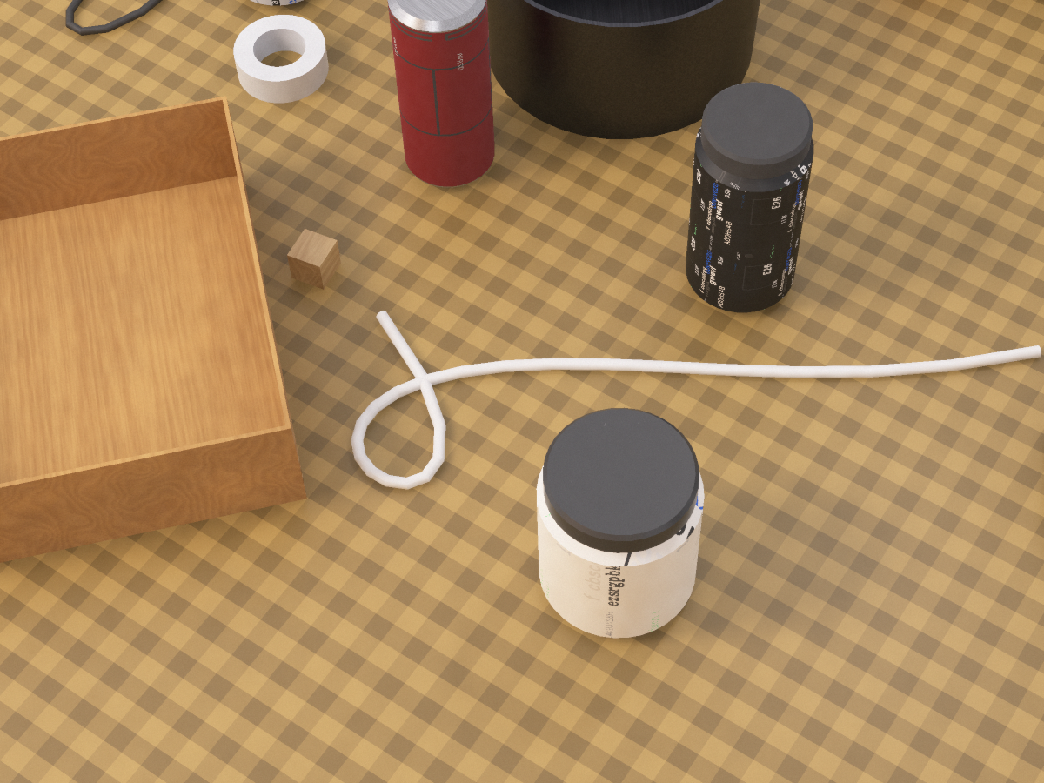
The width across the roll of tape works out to 5.4 centimetres.
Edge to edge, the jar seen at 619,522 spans 7.6 centimetres.
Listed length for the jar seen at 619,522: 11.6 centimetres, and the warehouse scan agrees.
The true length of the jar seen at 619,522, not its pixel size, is 11.6 centimetres.
